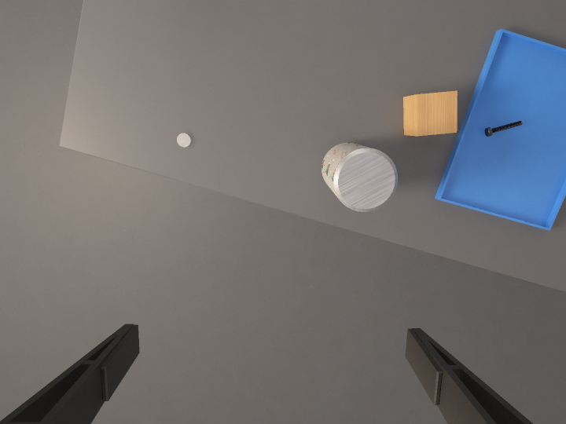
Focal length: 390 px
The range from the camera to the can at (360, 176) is 15.5 inches.
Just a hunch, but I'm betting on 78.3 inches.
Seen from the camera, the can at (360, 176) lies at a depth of 15.5 inches.
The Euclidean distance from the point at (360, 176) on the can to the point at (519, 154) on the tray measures 10.3 inches.
